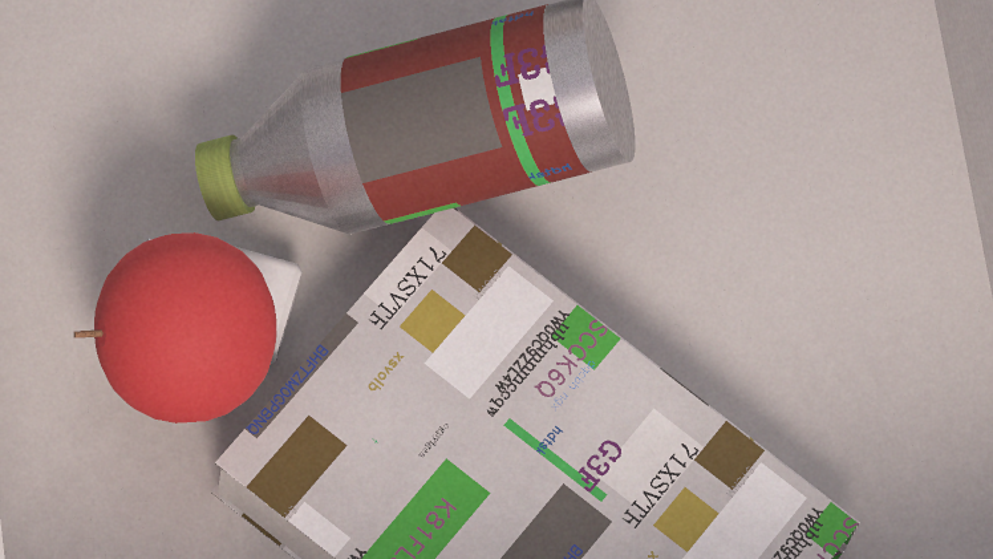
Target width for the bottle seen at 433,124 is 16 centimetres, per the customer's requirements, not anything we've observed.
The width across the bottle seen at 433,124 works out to 6 centimetres.
